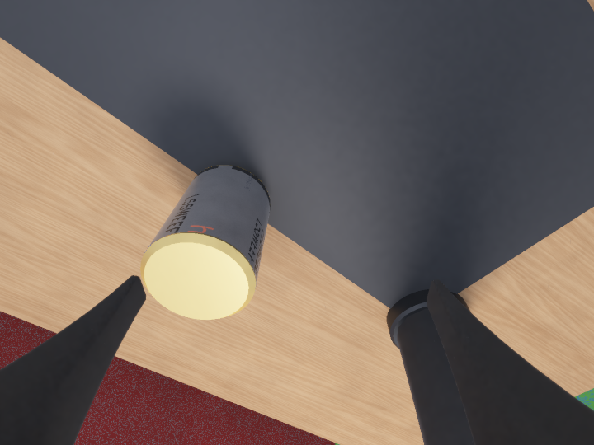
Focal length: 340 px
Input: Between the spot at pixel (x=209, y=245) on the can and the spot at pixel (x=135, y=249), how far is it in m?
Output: 0.185
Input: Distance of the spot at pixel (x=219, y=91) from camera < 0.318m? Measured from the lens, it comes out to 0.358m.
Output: No
